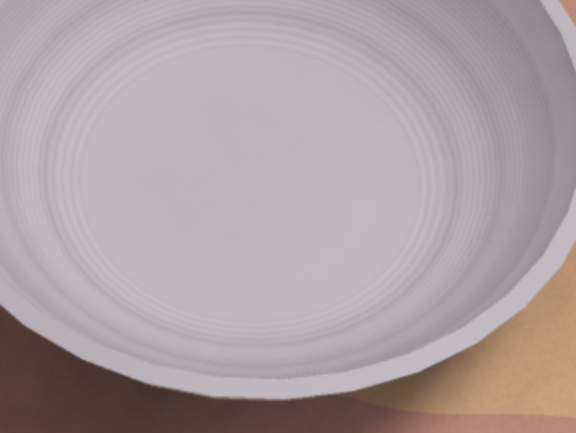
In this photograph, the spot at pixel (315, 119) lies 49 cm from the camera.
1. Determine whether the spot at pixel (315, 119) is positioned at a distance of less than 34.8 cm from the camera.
No
